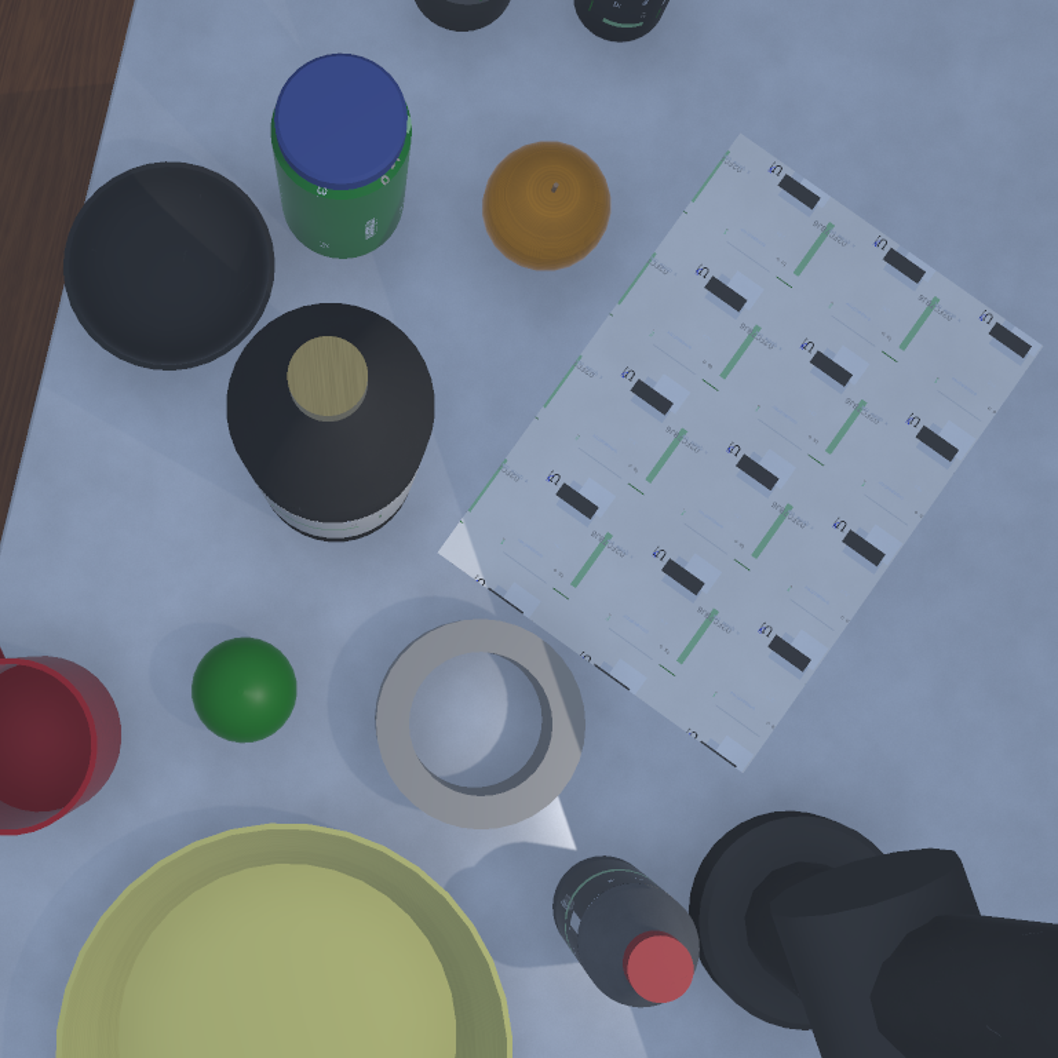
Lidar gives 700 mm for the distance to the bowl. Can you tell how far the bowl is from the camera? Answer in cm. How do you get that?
Distance = 70.0 cm (from the question)
So the depth is 70.0 cm.
